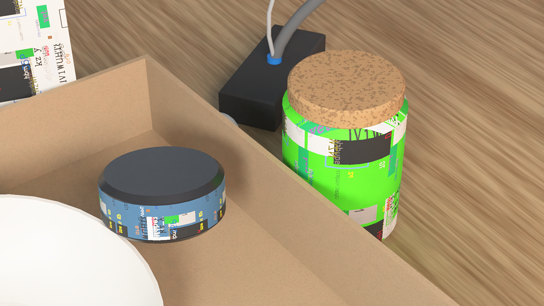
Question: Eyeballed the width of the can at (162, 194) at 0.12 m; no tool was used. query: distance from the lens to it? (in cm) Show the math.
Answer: Physical span ≈ 8.2 cm
Edge pixels: (99, 198), (224, 191)
Span in pixels = √((224 − 99)² + (198 − 191)²) = 125 px
Focal length ≈ 920 px
Distance = focal length × physical span / span in pixels = 920 × 8.2 / 125 = 60.4 cm
